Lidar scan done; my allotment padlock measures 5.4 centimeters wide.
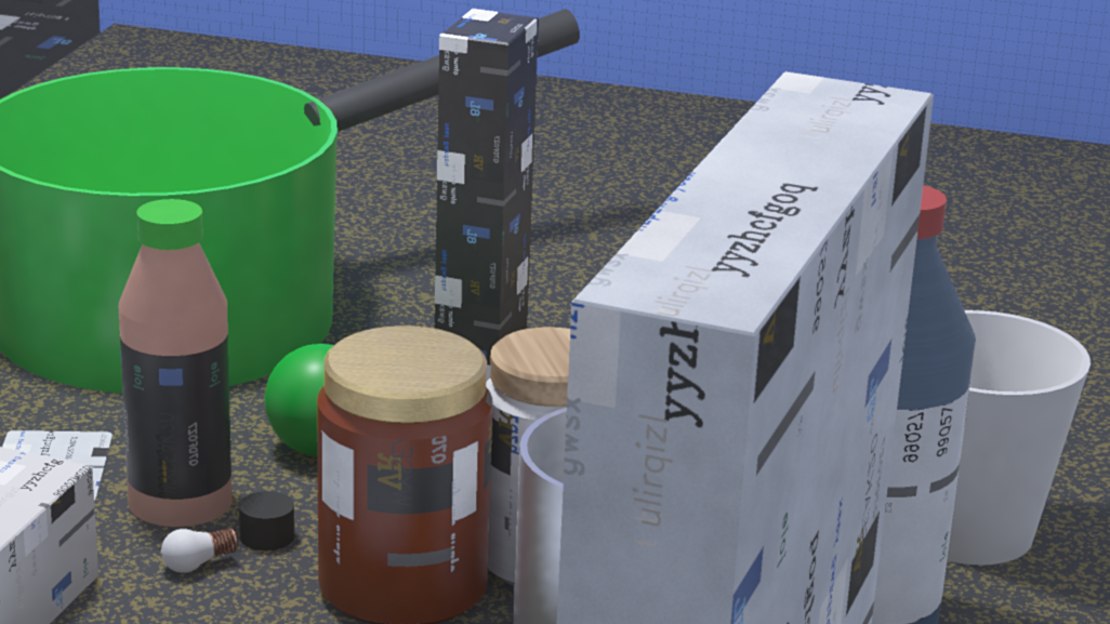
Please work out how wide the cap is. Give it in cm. Approx. 2.6 centimeters.
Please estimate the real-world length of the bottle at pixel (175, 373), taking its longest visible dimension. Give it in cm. Approx. 15.9 centimeters.
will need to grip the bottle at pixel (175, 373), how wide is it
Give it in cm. Approx. 5 centimeters.
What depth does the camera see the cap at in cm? Approx. 113.5 centimeters.
